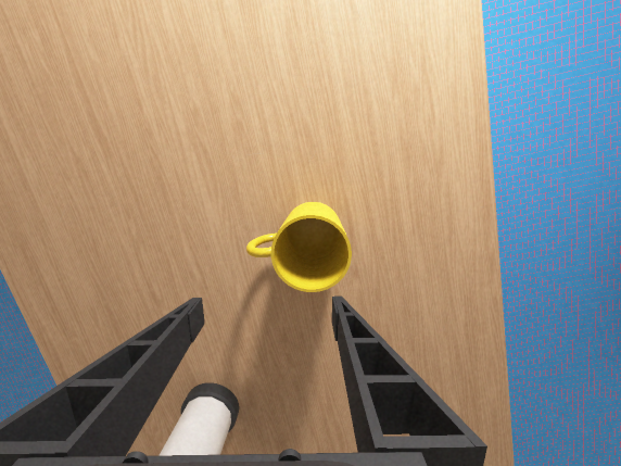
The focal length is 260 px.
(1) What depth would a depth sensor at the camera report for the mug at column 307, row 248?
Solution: ~14.2 inches
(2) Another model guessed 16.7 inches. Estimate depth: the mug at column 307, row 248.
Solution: ~14.2 inches
